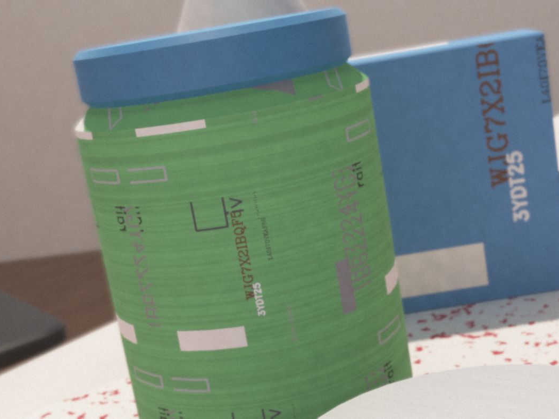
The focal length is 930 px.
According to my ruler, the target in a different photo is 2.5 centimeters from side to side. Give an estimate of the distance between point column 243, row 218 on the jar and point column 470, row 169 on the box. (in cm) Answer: 13 centimeters.
